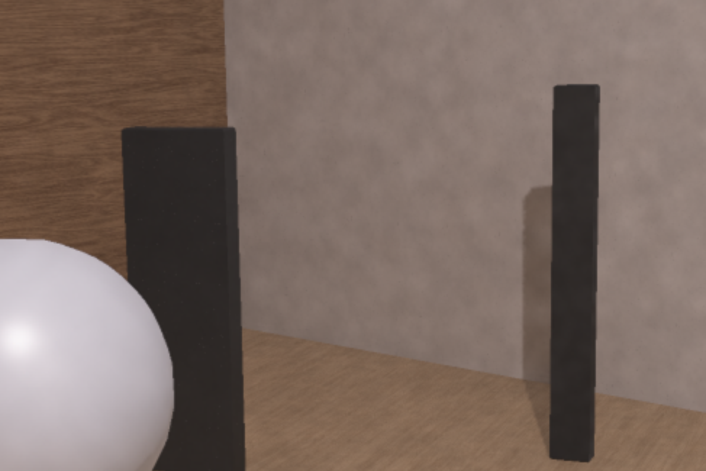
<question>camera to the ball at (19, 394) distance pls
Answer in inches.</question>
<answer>11.8</answer>
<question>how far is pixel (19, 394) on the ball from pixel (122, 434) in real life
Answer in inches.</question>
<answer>0.9</answer>
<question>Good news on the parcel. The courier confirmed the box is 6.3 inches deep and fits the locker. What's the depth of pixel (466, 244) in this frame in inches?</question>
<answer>158.8</answer>
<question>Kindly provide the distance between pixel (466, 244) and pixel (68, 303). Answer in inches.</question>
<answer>147.3</answer>
